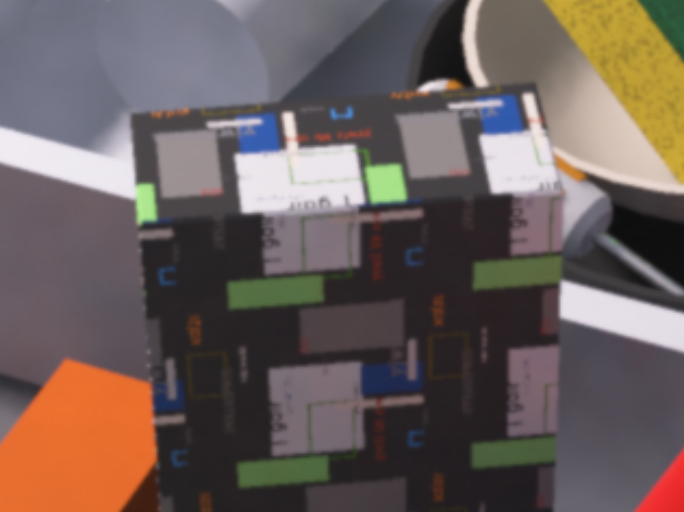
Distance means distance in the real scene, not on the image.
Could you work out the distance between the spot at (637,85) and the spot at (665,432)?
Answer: about 12.4 cm
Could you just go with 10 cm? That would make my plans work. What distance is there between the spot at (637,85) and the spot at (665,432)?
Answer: about 12.4 cm
